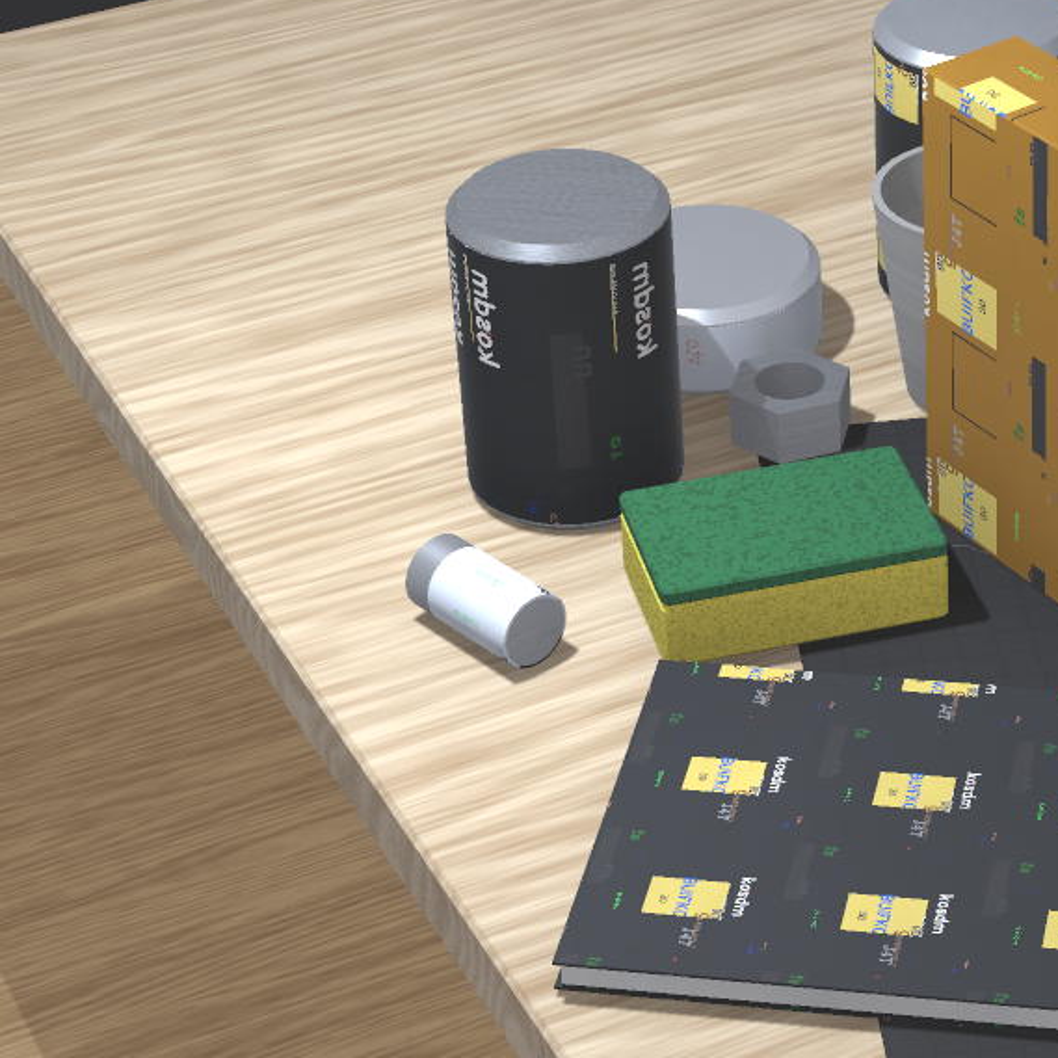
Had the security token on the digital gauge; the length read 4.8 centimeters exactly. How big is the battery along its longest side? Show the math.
Depth ≈ 120.2 cm
Edges: (414, 555), (557, 645)
Size in the image = √((557 - 414)² + (645 - 555)²) = 169 px
Focal length ≈ 3760 px
Actual size = depth · size in the image / focal length = 120.2 · 169 / 3760 = 5.4 cm
